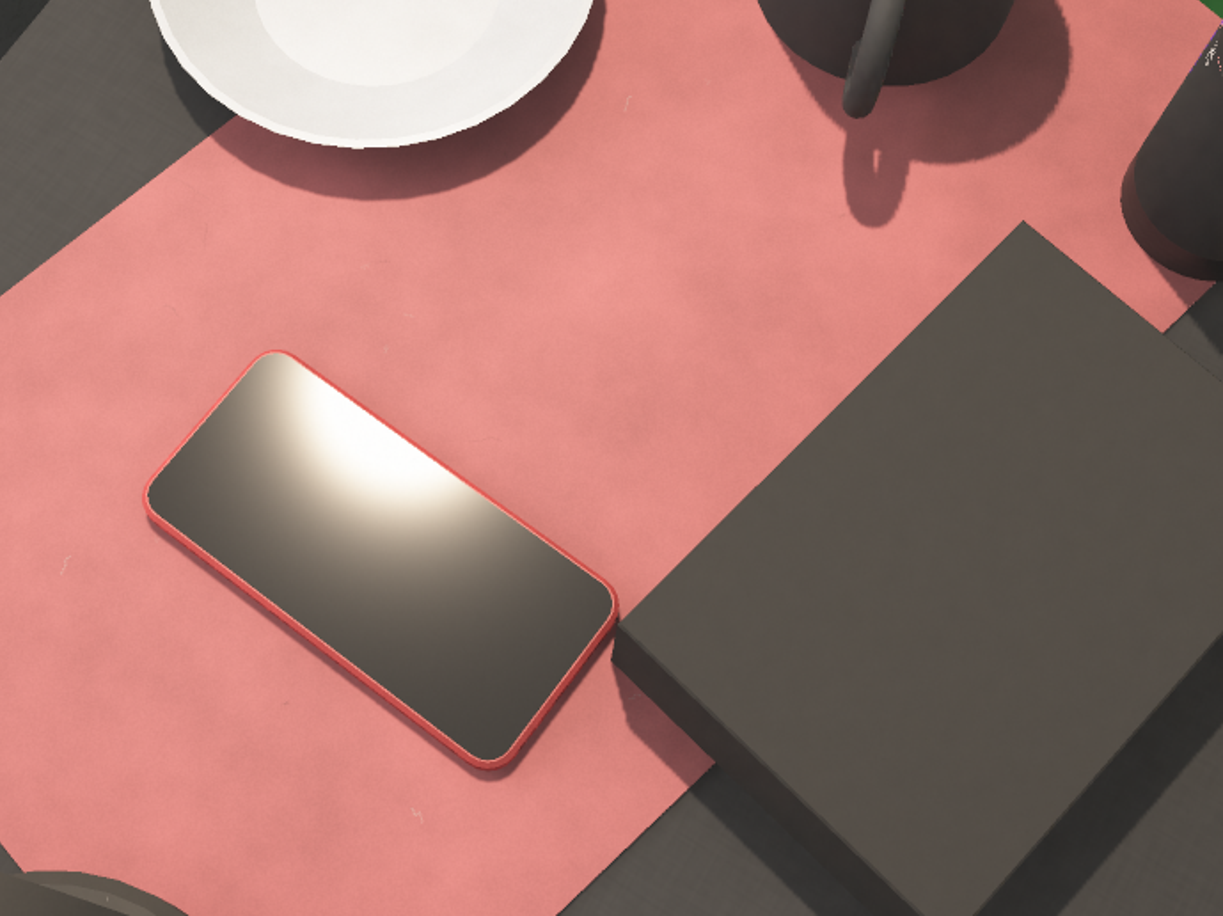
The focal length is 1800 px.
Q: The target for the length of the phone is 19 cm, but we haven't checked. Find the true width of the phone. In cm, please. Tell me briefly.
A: I'd estimate 6.7 cm.
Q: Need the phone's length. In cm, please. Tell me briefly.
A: 14 cm, roughly.
